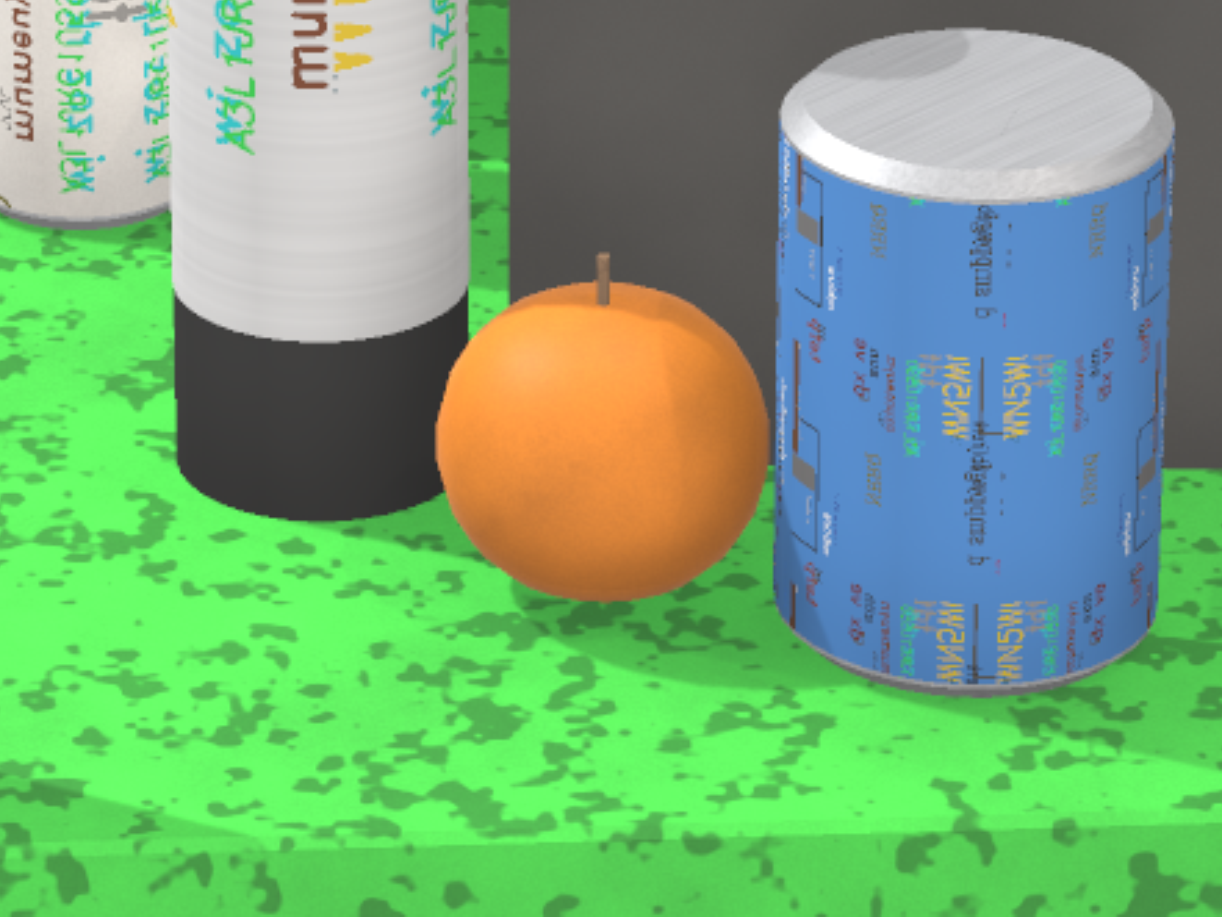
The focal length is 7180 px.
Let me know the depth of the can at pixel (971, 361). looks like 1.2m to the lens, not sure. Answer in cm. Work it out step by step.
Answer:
Physical span: about 12.6 cm
Opposite edges: (967, 696), (978, 32)
Span in pixels = sqrt((978 - 967)^2 + (696 - 32)^2) = 664 px
Depth = focal length * physical span / span in pixels = 7180 * 12.6 / 664 = 136.2 cm
